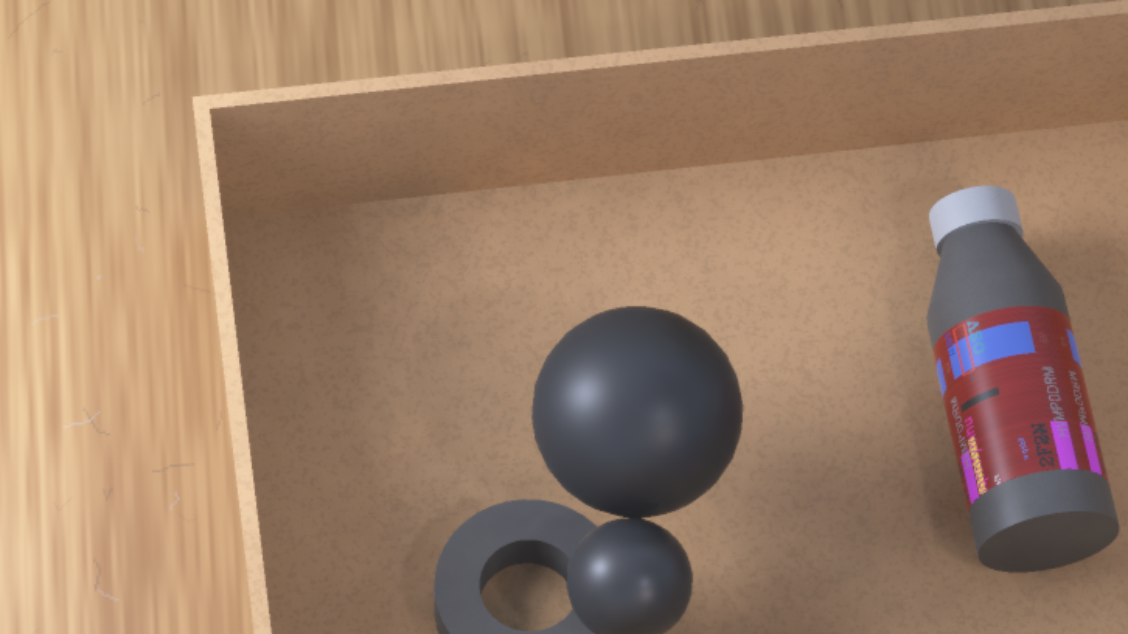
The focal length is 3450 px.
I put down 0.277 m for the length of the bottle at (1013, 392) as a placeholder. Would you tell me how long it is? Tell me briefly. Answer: around 0.131 m
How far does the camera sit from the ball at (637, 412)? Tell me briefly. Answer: The depth is 1.056 m.
